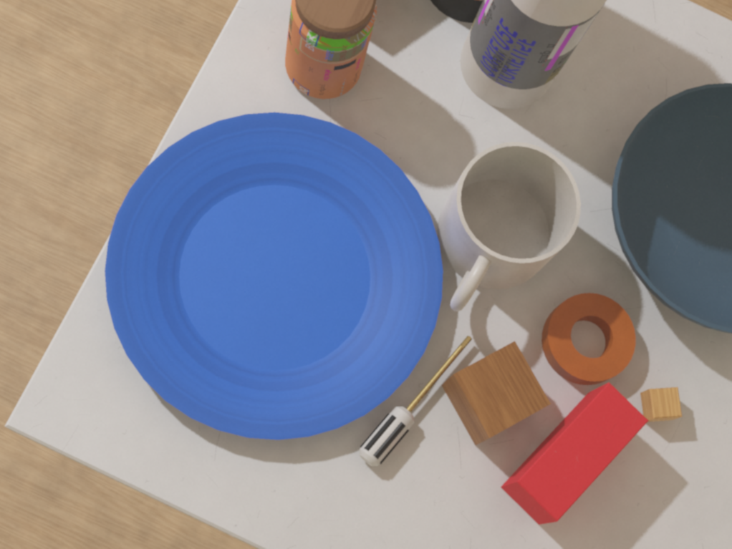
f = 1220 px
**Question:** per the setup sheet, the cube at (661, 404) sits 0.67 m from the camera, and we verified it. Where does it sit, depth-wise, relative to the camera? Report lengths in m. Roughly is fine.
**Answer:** 0.67 m

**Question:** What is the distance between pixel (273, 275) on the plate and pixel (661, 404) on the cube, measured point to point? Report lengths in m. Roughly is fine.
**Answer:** 0.22 m

